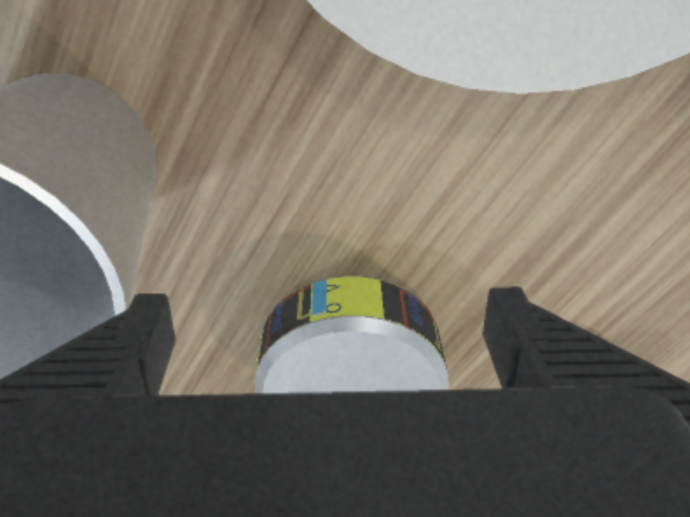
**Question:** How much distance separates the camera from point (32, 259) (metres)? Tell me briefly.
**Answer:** I'd estimate 0.222 m.

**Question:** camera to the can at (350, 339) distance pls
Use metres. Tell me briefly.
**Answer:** The depth is 0.24 m.

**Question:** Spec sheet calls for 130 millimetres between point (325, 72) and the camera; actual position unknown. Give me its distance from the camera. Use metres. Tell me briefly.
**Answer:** I'd say 0.211 m.

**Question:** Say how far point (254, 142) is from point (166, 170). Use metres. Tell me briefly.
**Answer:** Estimated: 0.038 m.

